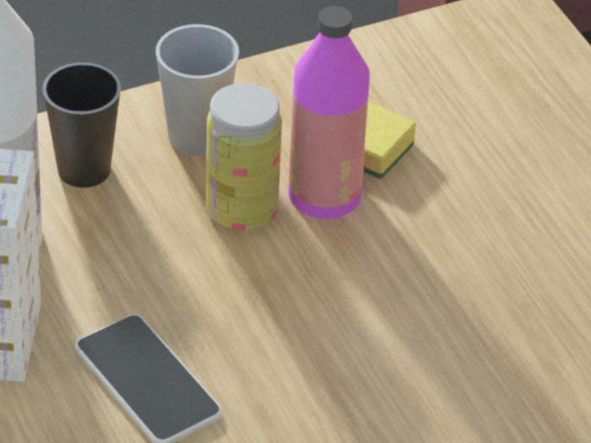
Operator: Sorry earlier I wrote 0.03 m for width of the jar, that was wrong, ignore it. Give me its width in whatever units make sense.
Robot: About 0.07 m across.
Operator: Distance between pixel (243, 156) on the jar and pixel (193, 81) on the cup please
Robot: Looks like 0.11 m.
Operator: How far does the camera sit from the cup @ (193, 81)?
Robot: Roughly 2.31 m.
